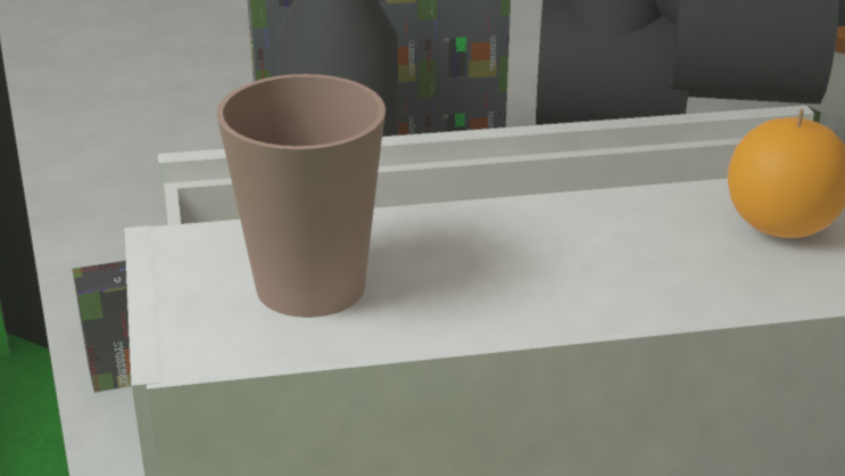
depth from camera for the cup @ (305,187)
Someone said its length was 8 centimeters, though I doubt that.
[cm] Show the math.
Physical size ≈ 12.6 cm
Edge pixels: (278, 312), (305, 74)
Size in the image = √((305 - 278)² + (312 - 74)²) = 240 px
Focal length ≈ 1470 px
Depth = focal length · physical size / size in the image = 1470 · 12.6 / 240 = 77.2 cm
